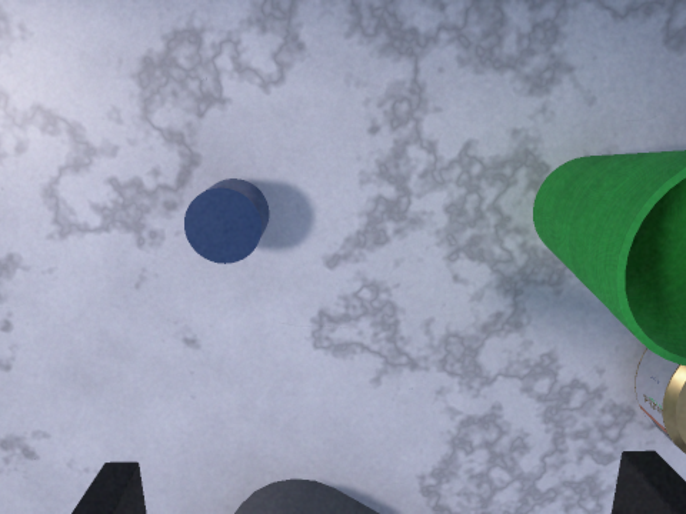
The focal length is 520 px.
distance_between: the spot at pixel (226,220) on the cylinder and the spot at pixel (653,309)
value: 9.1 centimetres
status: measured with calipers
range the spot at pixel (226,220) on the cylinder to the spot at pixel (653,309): 9.1 centimetres
